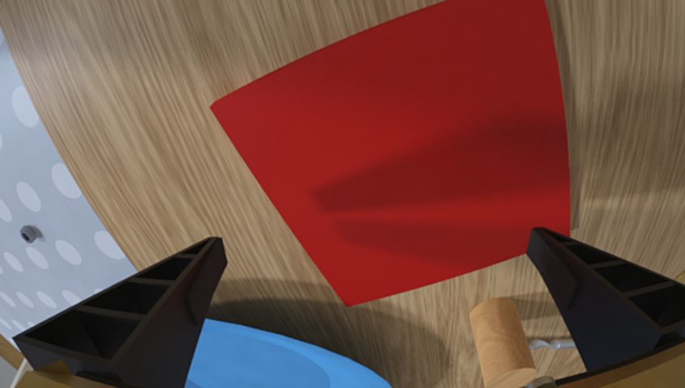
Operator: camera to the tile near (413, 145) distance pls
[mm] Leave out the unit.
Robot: 110
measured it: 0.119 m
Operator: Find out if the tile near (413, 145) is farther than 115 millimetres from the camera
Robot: yes
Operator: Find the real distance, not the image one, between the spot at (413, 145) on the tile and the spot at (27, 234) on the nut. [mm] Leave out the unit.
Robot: 229
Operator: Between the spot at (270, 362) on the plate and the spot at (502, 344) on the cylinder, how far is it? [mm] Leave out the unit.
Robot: 147
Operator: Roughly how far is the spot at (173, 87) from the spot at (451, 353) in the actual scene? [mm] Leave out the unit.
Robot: 220
